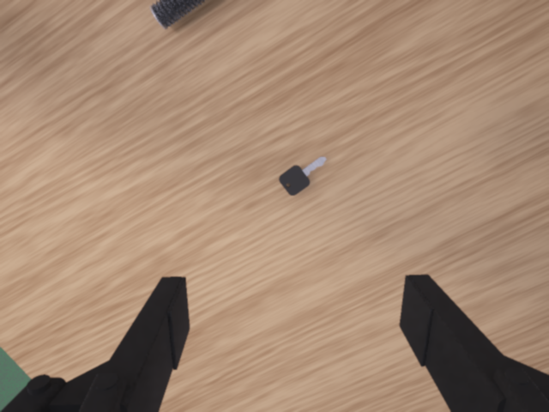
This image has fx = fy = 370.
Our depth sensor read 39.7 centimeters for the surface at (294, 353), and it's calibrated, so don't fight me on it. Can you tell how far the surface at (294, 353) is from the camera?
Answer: 39.7 centimeters.
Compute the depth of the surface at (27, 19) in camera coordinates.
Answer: Depth: 30.1 centimeters.
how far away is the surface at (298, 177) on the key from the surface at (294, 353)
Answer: Straight line: 19.3 centimeters.
